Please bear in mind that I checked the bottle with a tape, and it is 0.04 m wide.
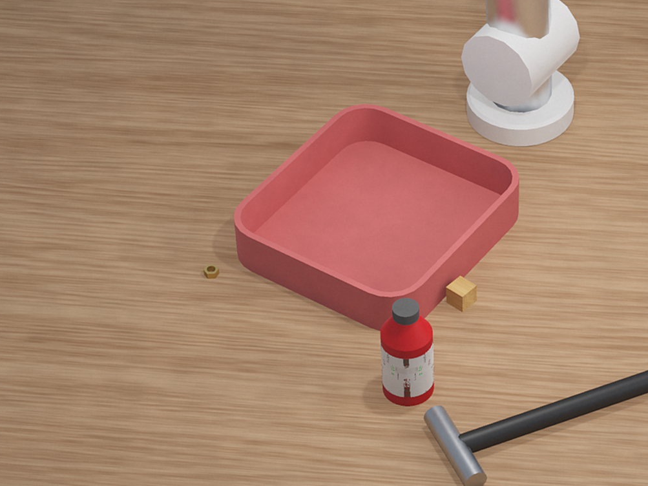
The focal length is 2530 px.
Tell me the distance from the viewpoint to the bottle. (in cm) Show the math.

Real size = 4.0 cm (given)
Edges: (381, 353), (433, 351)
Size in the image = sqrt((433 - 381)^2 + (353 - 351)^2) = 52 px
Distance = focal length * real size / size in the image = 2530 * 4.0 / 52 = 194.6 cm
